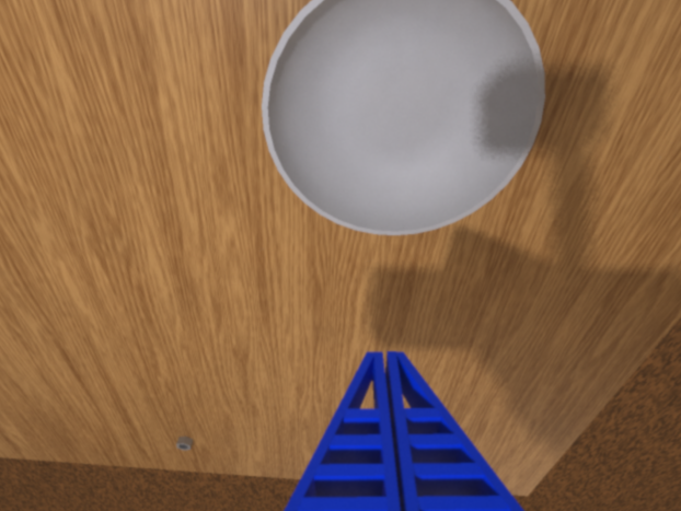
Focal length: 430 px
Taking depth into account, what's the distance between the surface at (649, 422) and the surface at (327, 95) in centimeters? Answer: Roughly 252.1 cm.
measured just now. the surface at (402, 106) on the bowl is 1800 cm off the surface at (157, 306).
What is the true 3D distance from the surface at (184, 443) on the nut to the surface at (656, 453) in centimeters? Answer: Around 266.3 cm, point to point.
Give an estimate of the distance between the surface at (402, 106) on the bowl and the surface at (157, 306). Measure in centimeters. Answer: 1800 cm can't be right. It looks like about 25.4 cm.
